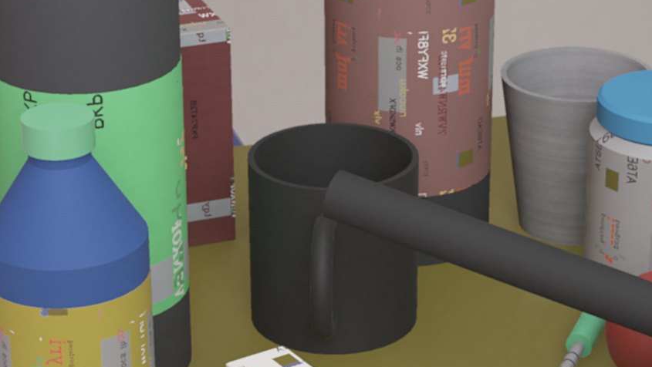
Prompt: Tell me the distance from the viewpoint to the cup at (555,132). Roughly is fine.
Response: 113 centimetres

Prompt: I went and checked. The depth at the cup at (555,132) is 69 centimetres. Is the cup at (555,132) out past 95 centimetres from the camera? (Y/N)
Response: N

